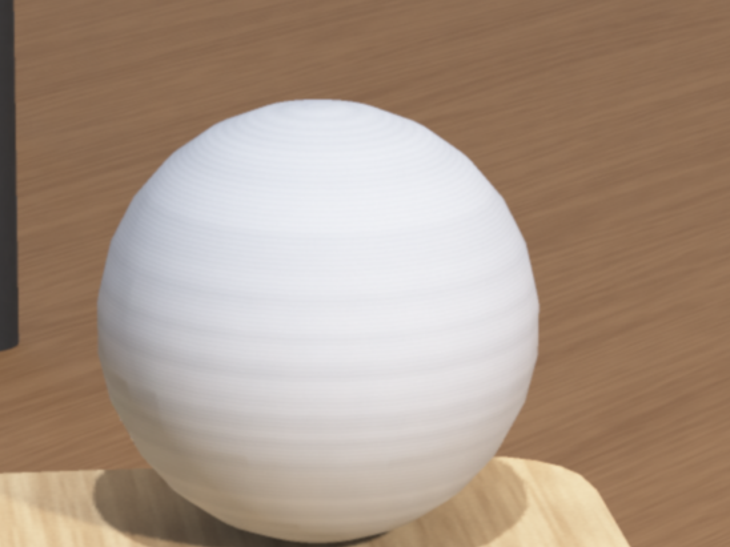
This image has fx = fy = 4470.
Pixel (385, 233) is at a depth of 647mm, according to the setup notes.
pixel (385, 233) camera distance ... 647mm
